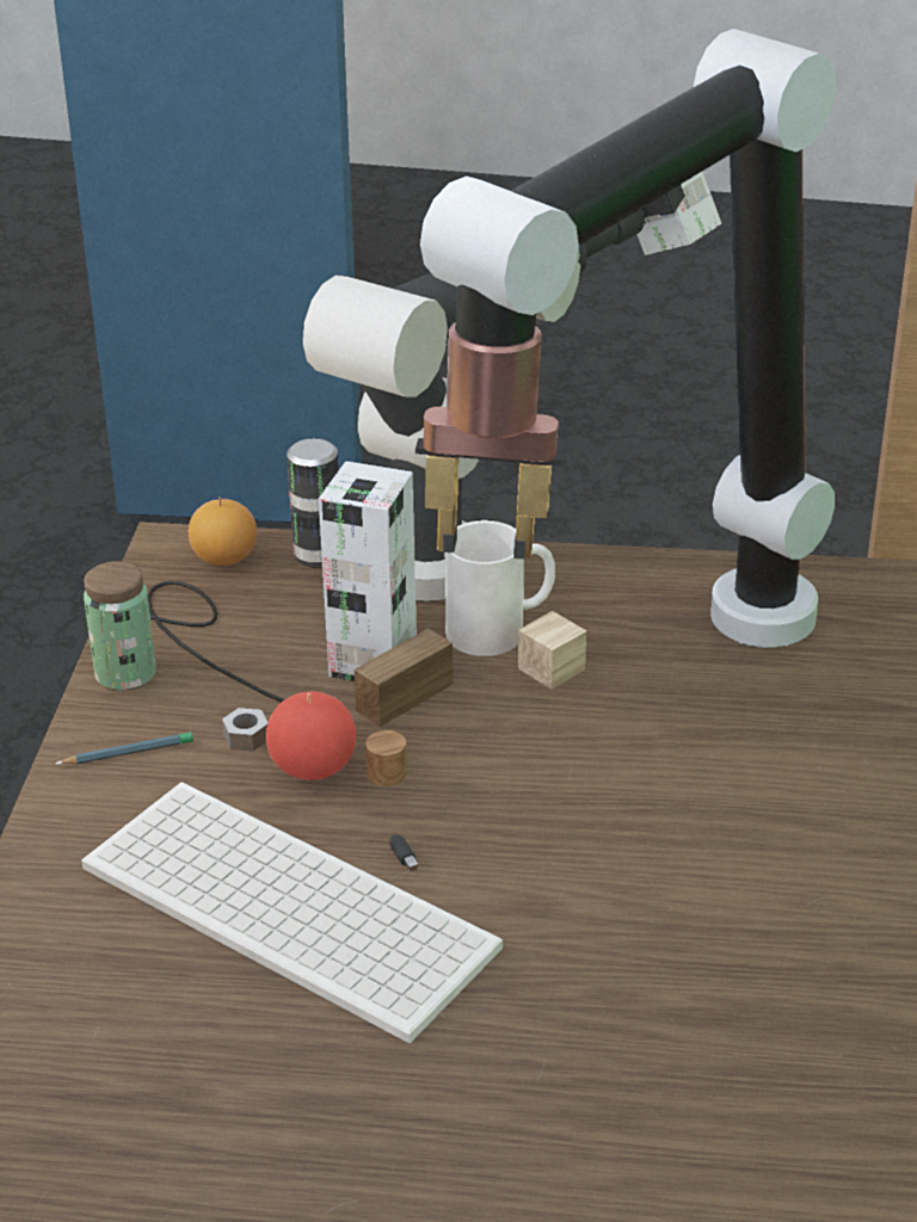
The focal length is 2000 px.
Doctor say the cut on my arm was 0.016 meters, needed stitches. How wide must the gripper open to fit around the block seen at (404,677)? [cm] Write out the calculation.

Distance: about 193.9 cm
Opposite edges: (389, 651), (418, 703)
Span in pixels = sqrt((418 - 389)^2 + (703 - 651)^2) = 60 px
Physical span = distance * span in pixels / focal length = 193.9 * 60 / 2000 = 5.8 cm
